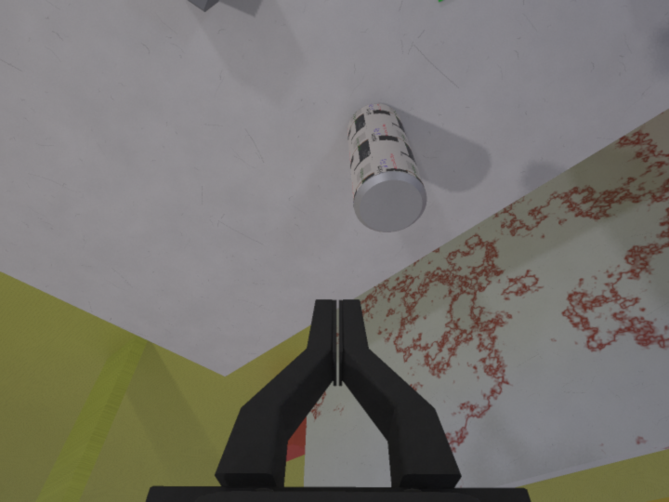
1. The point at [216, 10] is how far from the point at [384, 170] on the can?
195 millimetres
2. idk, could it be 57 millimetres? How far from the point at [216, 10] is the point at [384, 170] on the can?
195 millimetres
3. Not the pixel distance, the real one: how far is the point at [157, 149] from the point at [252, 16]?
162 millimetres
